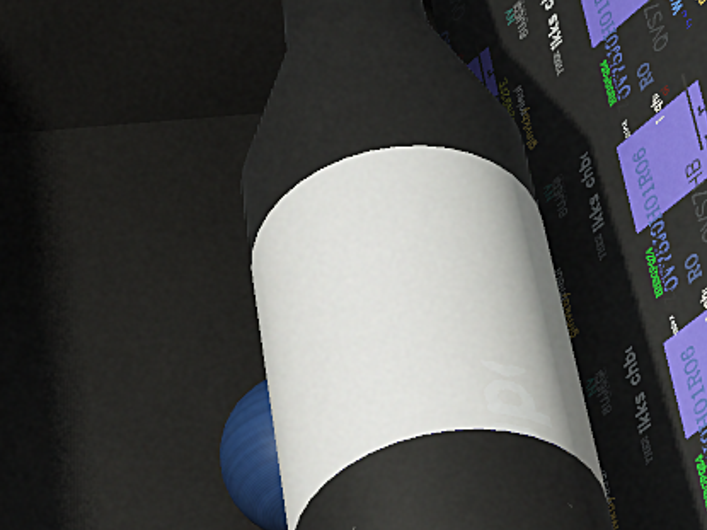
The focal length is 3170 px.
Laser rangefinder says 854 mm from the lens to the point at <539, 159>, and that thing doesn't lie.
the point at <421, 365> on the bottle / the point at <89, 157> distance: 314 mm.
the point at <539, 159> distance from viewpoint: 854 mm.
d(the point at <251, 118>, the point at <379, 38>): 220 mm.
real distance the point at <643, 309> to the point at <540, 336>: 67 mm.
